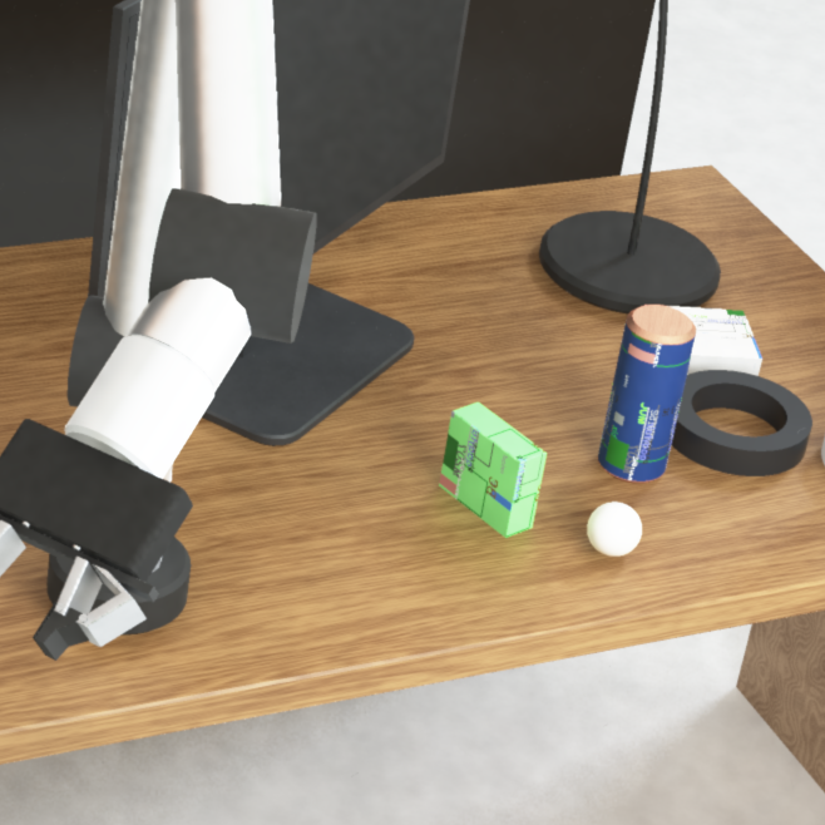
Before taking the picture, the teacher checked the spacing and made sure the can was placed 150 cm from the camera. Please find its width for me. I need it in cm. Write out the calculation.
Depth = 150.0 cm, as given
Edge pixels: (611, 386), (680, 401)
Size in pixels = √((680 - 611)² + (401 - 386)²) = 71 px
Focal length ≈ 2840 px
Real size = depth × size in pixels / focal length = 150.0 × 71 / 2840 = 3.8 cm
